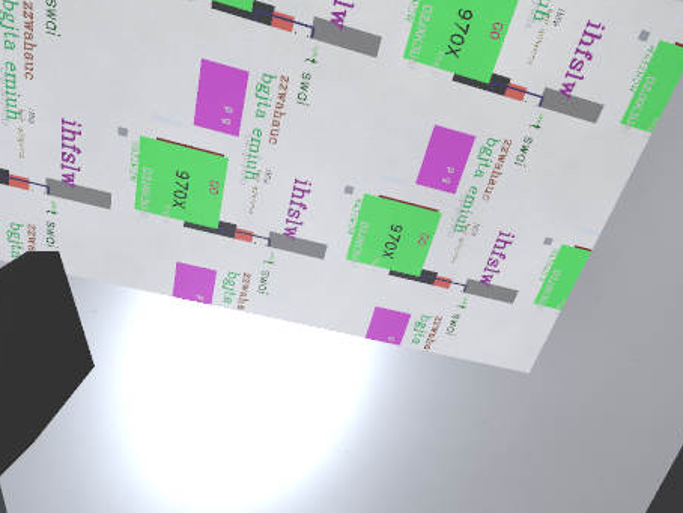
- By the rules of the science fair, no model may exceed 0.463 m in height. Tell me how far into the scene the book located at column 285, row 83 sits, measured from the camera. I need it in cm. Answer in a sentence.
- The depth is 15.7 cm.
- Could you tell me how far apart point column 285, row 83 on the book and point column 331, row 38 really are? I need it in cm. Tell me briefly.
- Around 1.9 cm.
